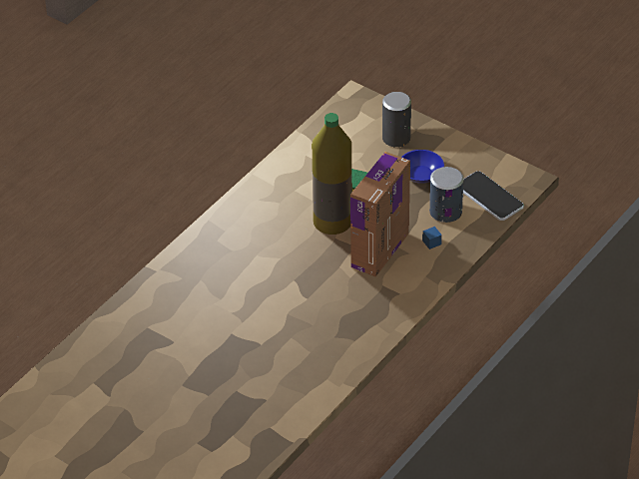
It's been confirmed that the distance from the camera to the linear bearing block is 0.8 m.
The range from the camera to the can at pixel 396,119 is 5.2 m.
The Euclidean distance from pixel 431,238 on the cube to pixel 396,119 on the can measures 0.3 m.
